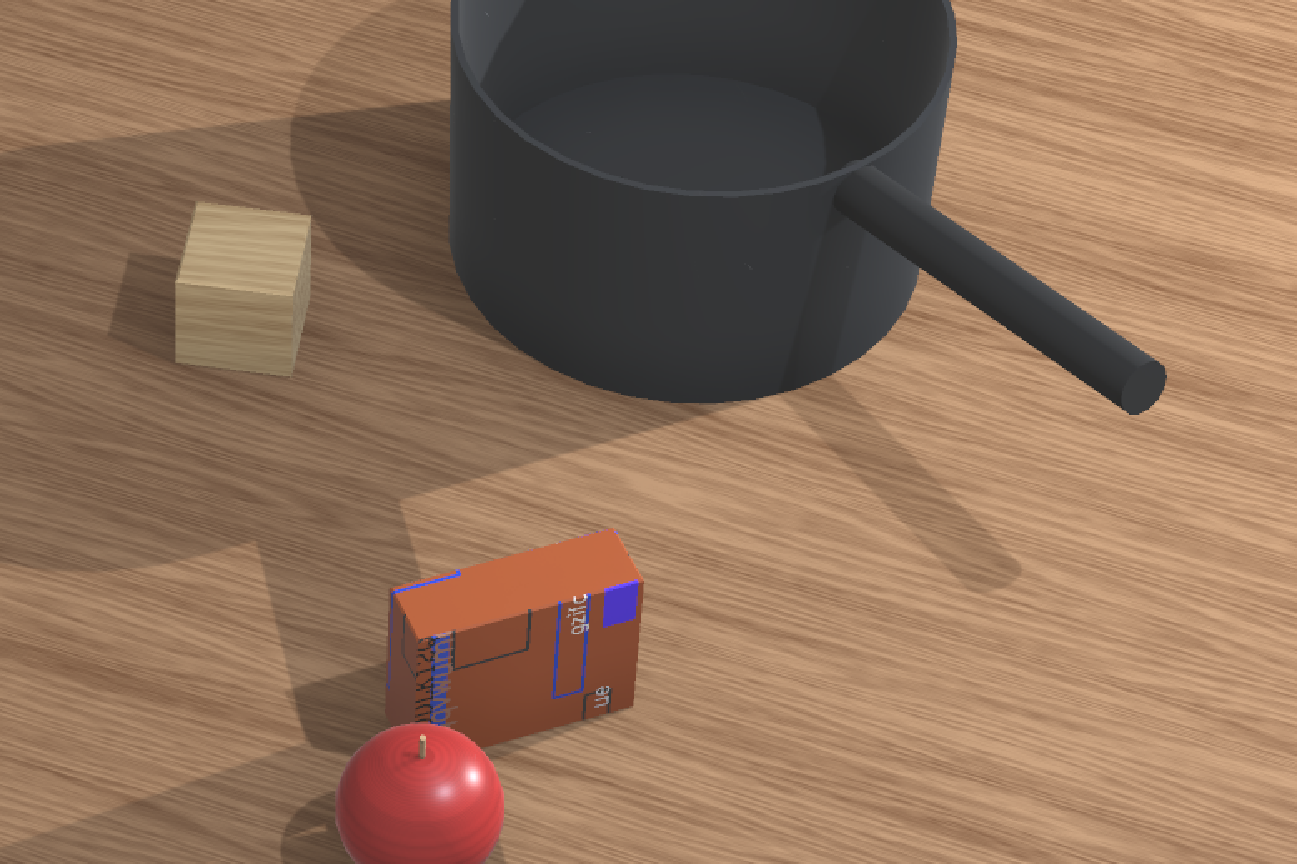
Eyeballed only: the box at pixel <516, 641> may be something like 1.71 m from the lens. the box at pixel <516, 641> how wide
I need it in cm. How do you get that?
Depth ≈ 196.0 cm
Opposite edges: (387, 681), (639, 613)
Apparent span = sqrt((639 - 387)^2 + (681 - 613)^2) = 261 px
Focal length ≈ 5320 px
Real span = depth * apparent span / focal length = 196.0 * 261 / 5320 = 9.6 cm
